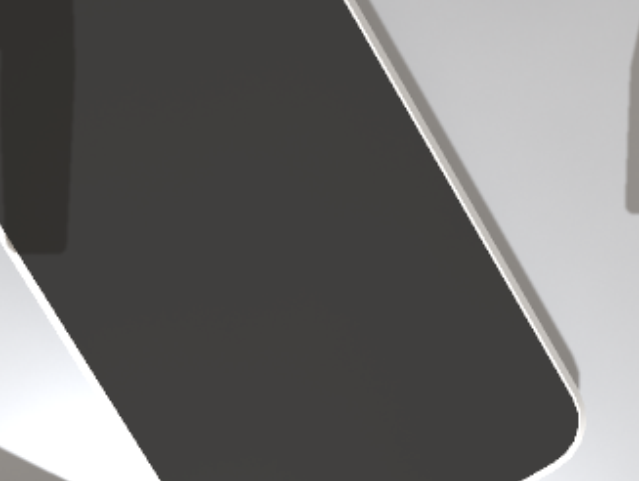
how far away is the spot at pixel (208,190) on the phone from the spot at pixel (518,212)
5.9 cm
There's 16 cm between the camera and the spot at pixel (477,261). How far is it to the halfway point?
8 cm
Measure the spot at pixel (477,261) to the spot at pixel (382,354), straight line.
2.3 cm
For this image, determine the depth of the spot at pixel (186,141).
15.6 cm
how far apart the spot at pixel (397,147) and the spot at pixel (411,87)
1.4 cm
